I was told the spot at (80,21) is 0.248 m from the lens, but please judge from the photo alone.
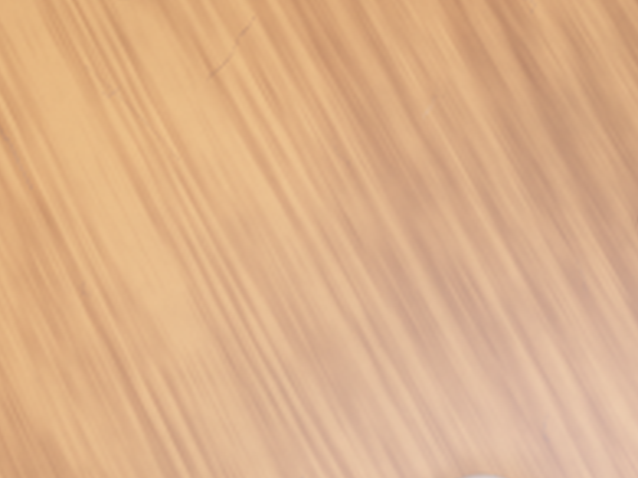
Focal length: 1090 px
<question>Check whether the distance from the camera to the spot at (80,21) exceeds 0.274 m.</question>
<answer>yes</answer>
